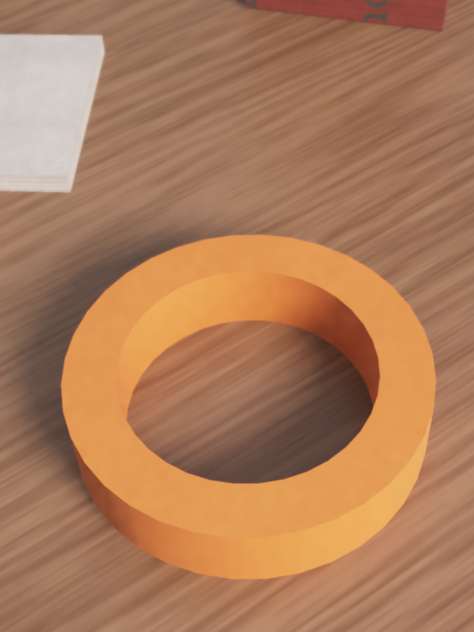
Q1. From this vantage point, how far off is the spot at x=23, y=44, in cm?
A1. Close to 43.3 cm.

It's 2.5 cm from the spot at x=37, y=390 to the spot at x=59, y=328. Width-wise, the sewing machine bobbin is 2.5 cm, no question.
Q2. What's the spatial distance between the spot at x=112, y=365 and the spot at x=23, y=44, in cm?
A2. It comes to 18.3 cm.

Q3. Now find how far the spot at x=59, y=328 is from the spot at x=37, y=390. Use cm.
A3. The answer is 2.5 cm.

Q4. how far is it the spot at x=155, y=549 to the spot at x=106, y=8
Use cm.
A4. Straight line: 26.2 cm.

